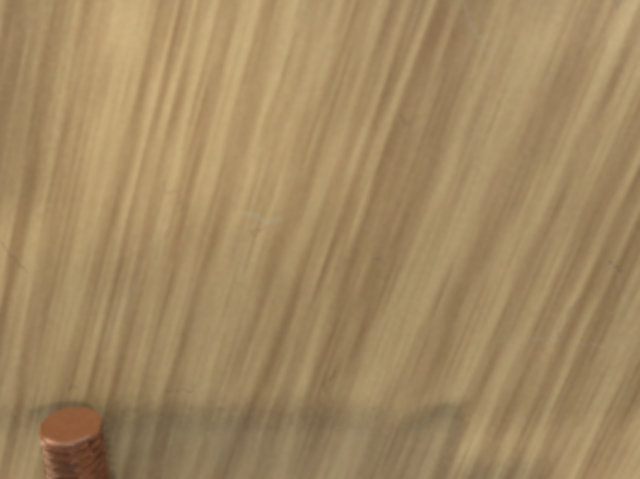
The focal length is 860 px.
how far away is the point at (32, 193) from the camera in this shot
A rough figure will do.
About 13 centimetres.
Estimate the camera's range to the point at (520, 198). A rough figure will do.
About 13 centimetres.
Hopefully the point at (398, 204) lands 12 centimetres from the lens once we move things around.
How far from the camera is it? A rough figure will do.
About 13 centimetres.
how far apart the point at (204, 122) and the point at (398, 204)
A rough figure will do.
About 3 centimetres.
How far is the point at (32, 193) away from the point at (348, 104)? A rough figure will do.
About 5 centimetres.
